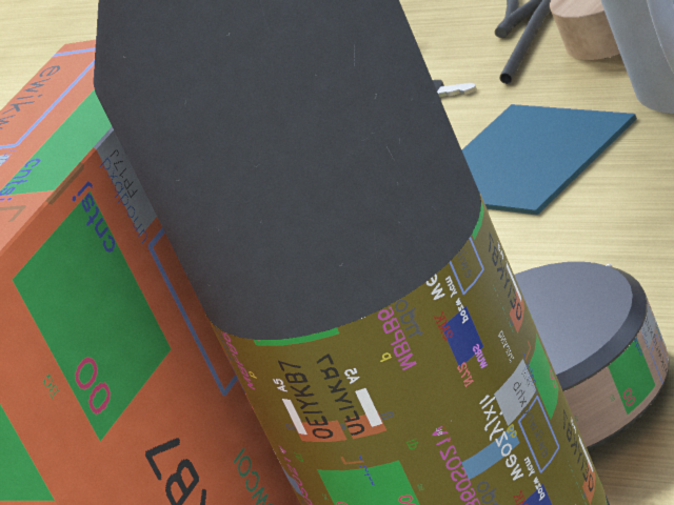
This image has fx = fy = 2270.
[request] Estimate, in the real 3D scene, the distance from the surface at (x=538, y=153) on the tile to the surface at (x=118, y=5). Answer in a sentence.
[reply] Measured in 3D, the distance from the surface at (x=538, y=153) on the tile to the surface at (x=118, y=5) is 0.423 m.
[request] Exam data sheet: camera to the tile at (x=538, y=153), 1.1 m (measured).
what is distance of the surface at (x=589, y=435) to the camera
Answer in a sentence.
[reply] Along the camera's viewing axis, the surface at (x=589, y=435) is 0.876 m out.
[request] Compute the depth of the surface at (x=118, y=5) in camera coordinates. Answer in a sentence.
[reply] The scene depth at the surface at (x=118, y=5) is 0.666 m.
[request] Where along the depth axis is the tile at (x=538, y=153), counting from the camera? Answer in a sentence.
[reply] Along the camera's viewing axis, the tile at (x=538, y=153) is 1.1 m out.
